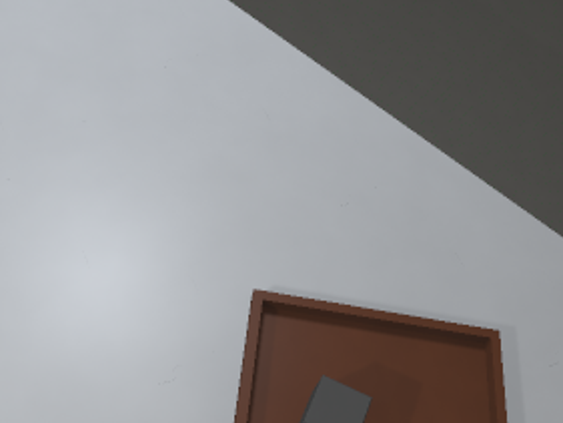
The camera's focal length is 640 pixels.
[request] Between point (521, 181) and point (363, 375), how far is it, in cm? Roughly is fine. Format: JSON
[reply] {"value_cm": 133}
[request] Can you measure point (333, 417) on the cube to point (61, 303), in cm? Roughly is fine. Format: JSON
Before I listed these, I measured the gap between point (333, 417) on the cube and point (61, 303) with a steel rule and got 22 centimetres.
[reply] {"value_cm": 22}
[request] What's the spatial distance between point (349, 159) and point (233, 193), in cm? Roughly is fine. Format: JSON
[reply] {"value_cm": 12}
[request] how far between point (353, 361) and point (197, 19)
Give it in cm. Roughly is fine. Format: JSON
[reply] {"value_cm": 40}
